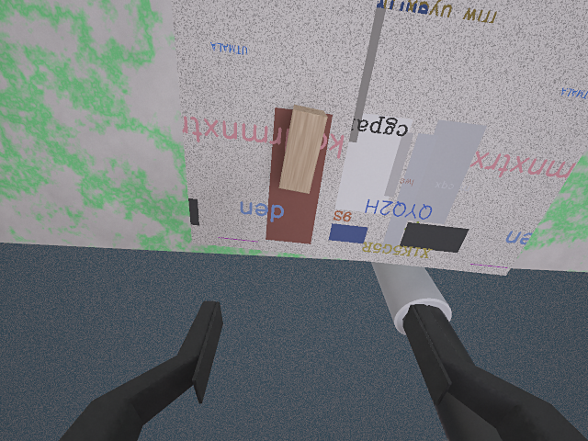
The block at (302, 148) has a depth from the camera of 270 mm.
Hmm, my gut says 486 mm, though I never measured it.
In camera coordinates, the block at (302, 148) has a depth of 270 mm.
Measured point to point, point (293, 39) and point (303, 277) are 1453 mm apart.
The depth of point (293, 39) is 270 mm.
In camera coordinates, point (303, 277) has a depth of 1621 mm.
